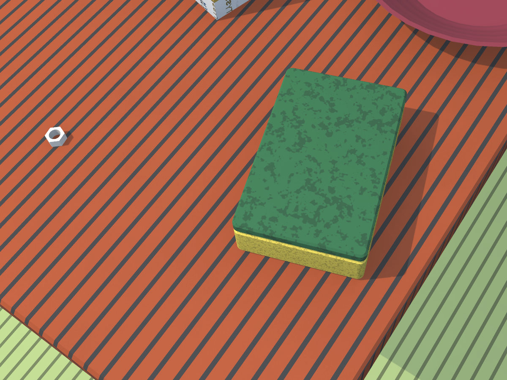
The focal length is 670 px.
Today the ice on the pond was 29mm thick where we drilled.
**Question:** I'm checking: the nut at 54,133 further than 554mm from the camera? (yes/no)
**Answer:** No.

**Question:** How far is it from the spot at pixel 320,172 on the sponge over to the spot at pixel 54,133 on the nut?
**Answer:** 155mm.

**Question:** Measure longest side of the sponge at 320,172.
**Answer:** 100mm.

